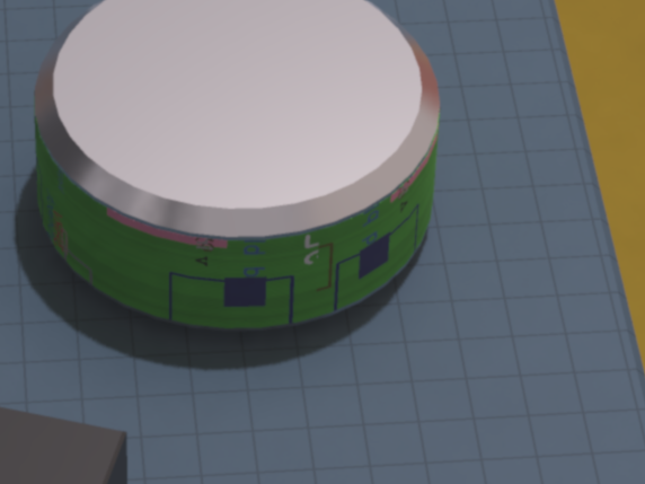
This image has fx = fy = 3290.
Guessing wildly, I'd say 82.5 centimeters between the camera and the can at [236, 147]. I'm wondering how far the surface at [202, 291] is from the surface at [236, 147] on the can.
~3 centimeters

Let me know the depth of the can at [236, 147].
~67.2 centimeters

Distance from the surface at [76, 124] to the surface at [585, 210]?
~11.5 centimeters

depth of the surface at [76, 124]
~67.5 centimeters

